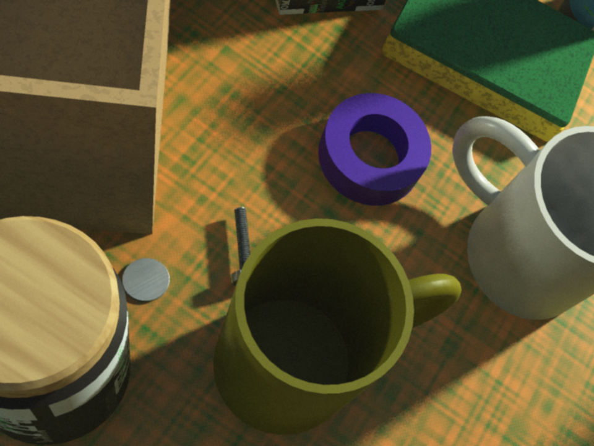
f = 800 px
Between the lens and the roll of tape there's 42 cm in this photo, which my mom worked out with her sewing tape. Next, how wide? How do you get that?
Depth = 42.0 cm (your figure)
Edge pixels: (326, 125), (422, 173)
Size in pixels = √((422 - 326)² + (173 - 125)²) = 107 px
Real size = depth × size in pixels / focal length = 42.0 × 107 / 800 = 5.6 cm
